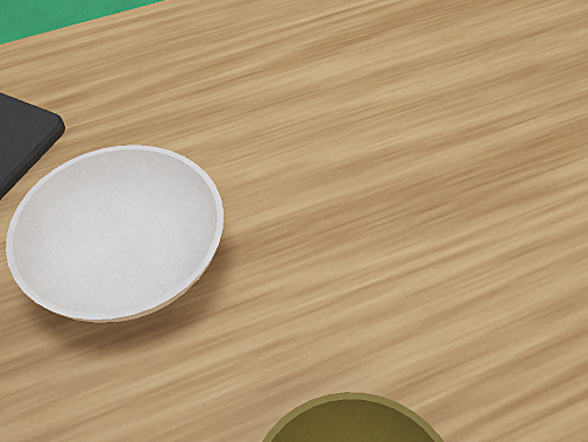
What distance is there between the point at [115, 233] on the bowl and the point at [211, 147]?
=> Roughly 0.076 m.
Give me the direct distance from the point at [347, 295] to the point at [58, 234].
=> Roughly 0.146 m.
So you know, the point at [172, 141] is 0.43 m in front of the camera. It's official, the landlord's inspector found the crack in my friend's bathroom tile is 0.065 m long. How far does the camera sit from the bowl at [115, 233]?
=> Roughly 0.383 m.
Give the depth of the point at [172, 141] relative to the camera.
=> 0.43 m.
